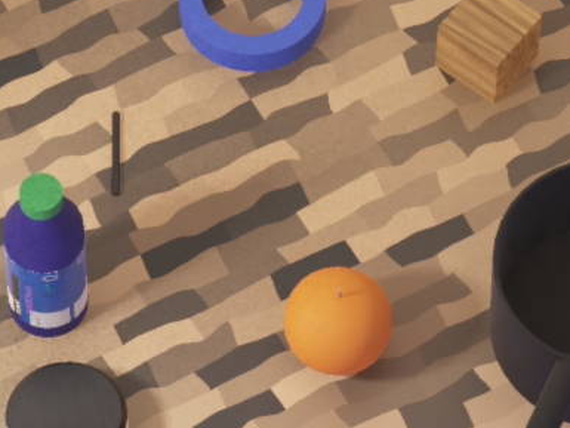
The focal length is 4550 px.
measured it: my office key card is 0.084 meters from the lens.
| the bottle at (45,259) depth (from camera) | 3.14 meters |
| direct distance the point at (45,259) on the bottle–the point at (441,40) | 0.37 meters |
